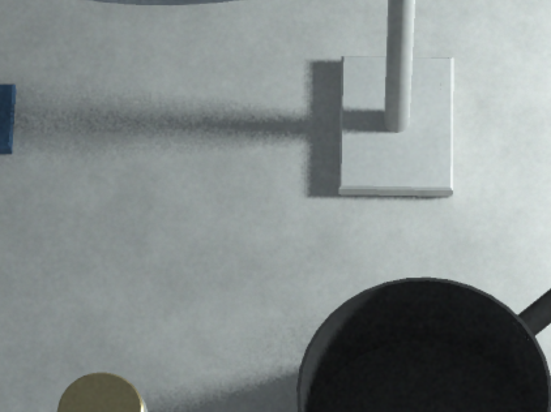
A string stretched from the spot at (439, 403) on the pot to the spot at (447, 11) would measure 0.37 meters.
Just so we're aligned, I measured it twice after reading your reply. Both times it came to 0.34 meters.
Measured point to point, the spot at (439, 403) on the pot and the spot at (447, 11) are 0.34 meters apart.
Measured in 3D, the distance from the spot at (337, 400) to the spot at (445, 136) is 0.23 meters.
